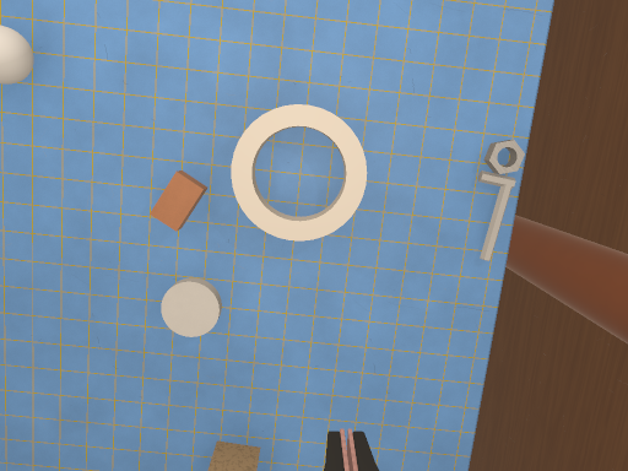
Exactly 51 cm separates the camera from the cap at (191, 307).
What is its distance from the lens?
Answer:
51 cm.
